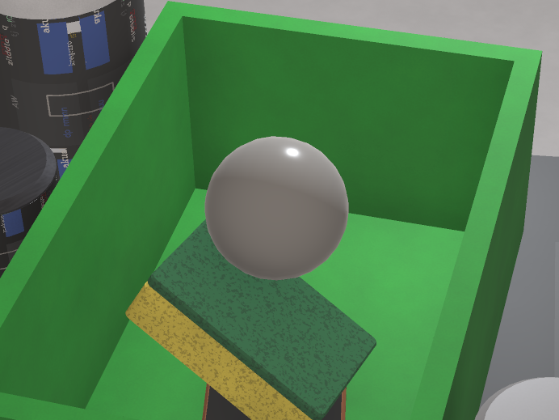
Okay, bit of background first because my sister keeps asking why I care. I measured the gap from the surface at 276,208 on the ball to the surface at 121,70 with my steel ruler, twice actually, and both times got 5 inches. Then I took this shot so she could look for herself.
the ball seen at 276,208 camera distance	23 inches
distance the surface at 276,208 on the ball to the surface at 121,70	5 inches
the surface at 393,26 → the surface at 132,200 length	59 inches
